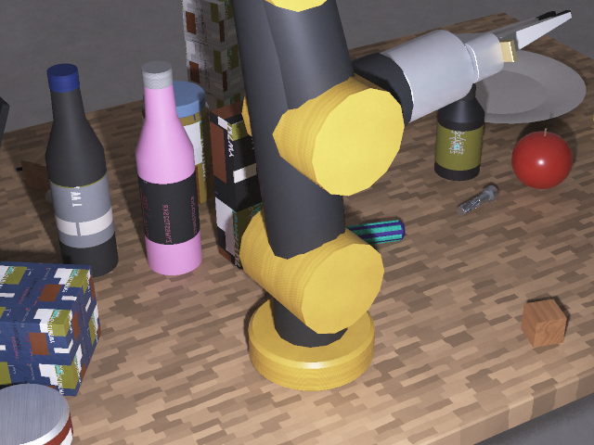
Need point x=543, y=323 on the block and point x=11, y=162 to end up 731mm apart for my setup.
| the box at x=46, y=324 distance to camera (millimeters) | 936 |
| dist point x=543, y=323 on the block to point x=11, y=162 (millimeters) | 708 |
